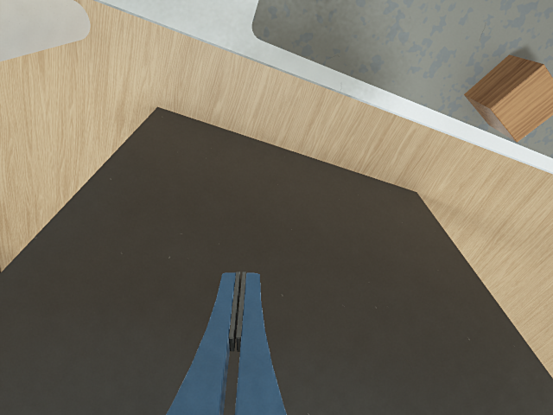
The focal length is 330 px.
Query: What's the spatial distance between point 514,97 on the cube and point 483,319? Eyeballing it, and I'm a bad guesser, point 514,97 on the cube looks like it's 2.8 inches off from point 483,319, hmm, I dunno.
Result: 20.6 inches
